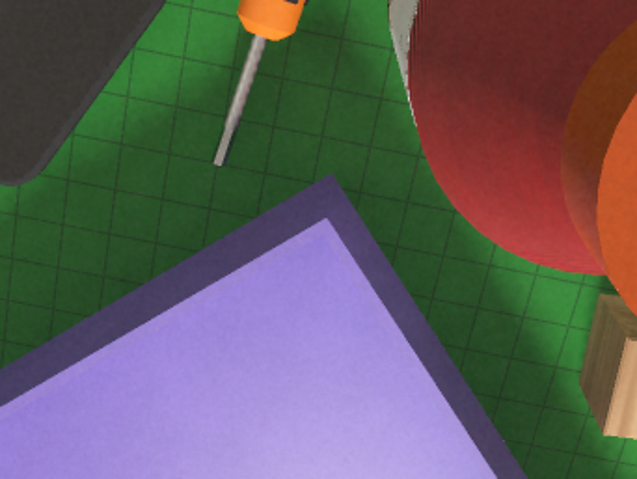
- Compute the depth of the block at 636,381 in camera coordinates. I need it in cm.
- 21.8 centimeters
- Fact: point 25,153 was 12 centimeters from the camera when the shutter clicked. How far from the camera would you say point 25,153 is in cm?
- 12 centimeters
